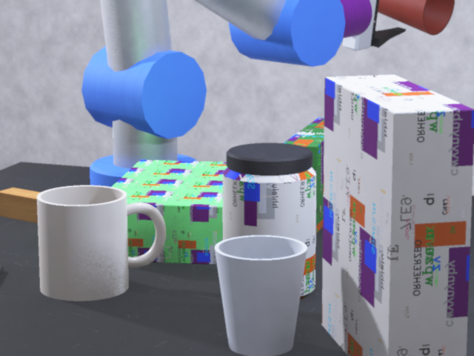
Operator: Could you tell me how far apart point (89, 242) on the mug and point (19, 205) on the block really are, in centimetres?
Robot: 31.4 cm
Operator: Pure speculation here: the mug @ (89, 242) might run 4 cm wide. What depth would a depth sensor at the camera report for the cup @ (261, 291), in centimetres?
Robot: 105.5 cm
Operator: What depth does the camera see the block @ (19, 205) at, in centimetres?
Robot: 150 cm
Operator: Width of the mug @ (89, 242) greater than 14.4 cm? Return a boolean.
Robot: False
